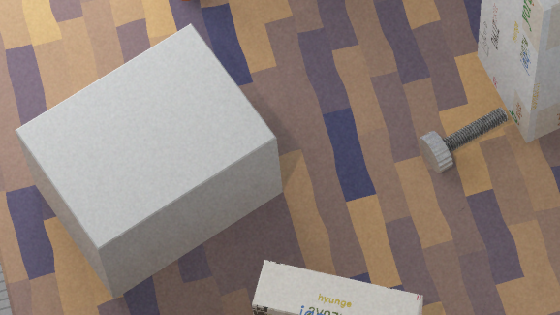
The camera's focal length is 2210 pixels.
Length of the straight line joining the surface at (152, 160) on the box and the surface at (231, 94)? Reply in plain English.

It comes to 0.06 m.

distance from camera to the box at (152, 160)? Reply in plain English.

It's roughly 1.24 m from the lens.

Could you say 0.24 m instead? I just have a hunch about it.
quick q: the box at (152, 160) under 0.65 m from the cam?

Nope.

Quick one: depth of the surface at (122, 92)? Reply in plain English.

About 1.25 m from the camera.

